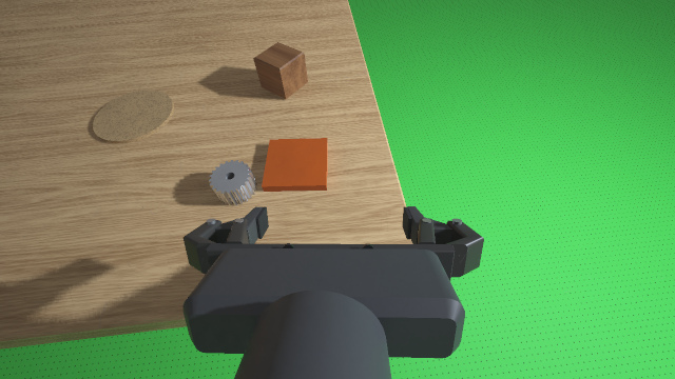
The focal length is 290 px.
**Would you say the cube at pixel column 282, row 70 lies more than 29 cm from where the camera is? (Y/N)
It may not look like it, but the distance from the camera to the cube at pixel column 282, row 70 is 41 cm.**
Y.

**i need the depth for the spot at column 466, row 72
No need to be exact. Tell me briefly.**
The range from the camera to the spot at column 466, row 72 is 217 cm.

